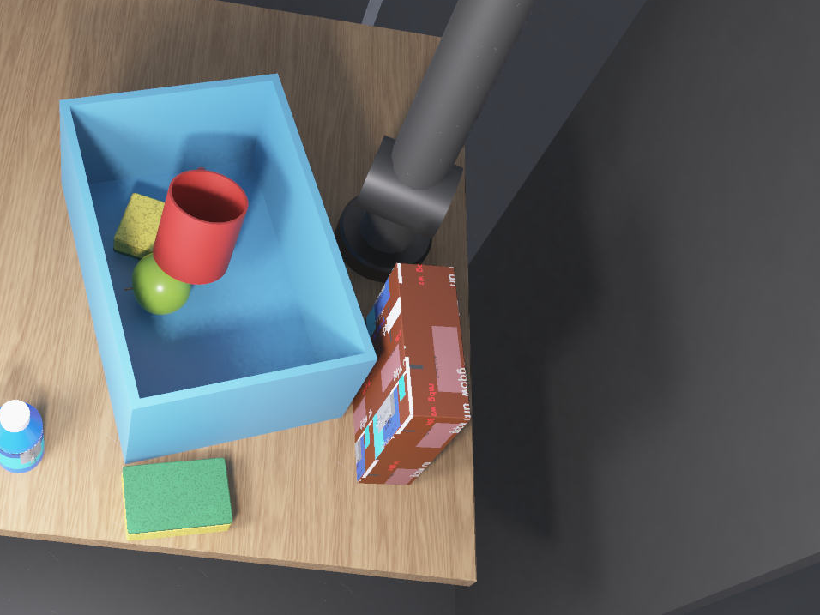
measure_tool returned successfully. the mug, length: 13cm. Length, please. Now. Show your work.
Physical span ≈ 13.0 cm (as stated)
No estimate is needed, so the answer is 13.0 cm.
